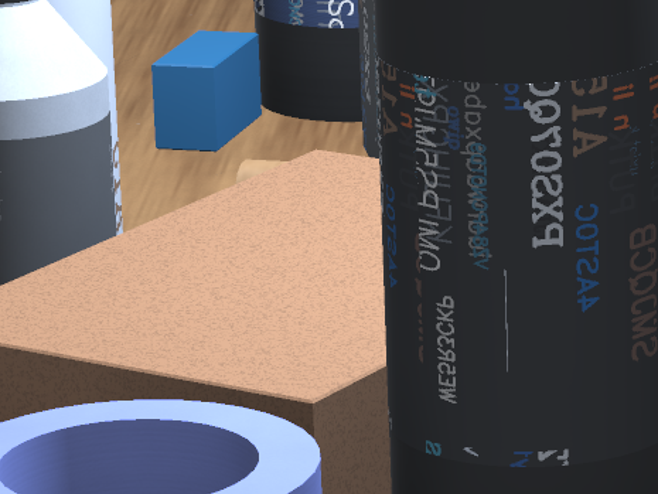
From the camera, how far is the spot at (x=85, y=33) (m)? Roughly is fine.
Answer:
Around 1.6 meters.
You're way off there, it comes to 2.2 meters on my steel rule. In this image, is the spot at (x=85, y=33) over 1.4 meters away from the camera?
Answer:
Yes.
